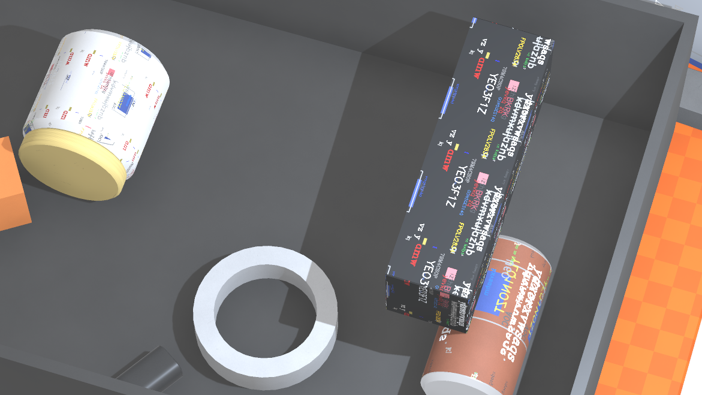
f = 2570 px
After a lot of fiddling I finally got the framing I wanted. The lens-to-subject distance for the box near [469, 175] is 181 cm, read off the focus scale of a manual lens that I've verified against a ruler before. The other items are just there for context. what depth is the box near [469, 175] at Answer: 181 cm
